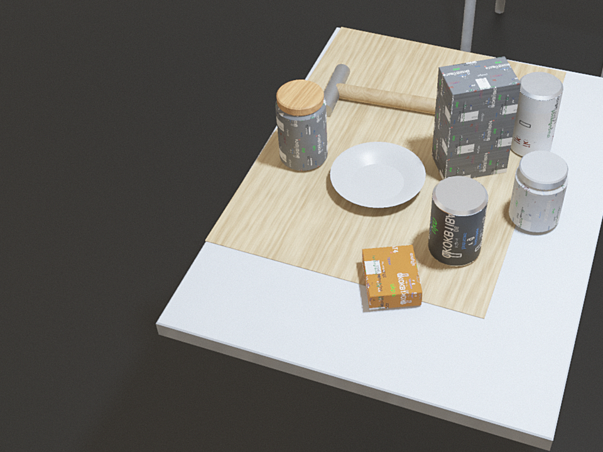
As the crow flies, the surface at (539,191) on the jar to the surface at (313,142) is 34 centimetres.
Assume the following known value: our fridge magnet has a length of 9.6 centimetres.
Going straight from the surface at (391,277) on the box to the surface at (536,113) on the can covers 35 centimetres.
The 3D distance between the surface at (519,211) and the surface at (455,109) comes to 17 centimetres.
